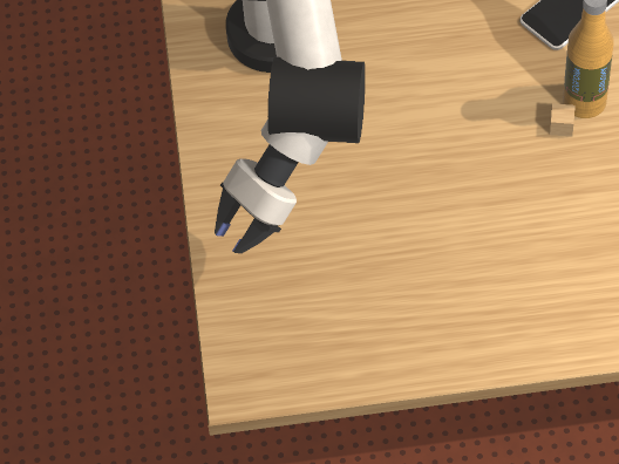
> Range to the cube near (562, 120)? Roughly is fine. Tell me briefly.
3.1 m from the camera.
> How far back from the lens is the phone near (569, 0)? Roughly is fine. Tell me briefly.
Depth: 3.2 m.
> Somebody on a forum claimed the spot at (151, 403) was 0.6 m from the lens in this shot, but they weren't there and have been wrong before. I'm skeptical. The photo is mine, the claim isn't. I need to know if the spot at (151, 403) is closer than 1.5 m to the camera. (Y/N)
N
